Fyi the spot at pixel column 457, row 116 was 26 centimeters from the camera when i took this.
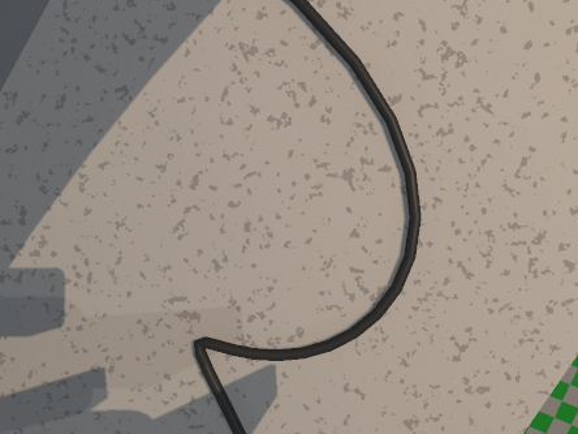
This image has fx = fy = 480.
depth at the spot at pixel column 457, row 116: 26 centimeters
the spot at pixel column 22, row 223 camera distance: 29.8 centimeters
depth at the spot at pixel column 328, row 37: 26 centimeters
